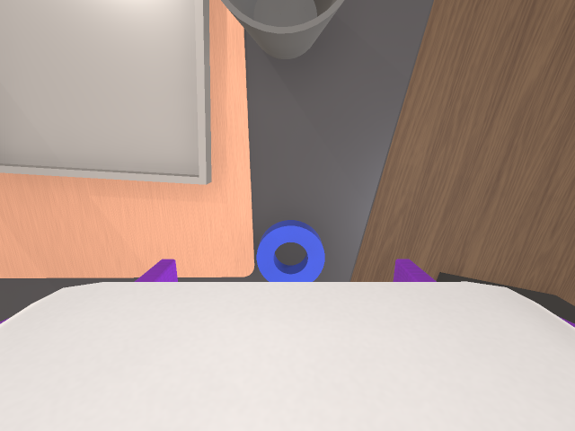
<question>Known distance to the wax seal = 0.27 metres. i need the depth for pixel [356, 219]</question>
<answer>Looks like 0.26 metres.</answer>
